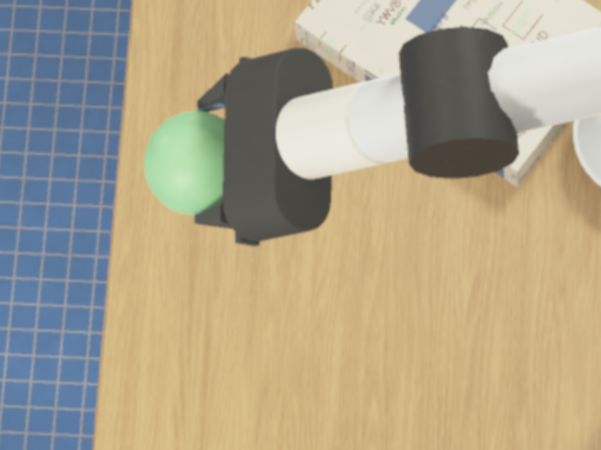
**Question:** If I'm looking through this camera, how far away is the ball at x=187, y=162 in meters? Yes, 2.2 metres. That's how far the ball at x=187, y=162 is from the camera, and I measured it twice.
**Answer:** 2.2 metres

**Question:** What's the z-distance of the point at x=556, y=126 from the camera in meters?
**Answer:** 2.5 metres

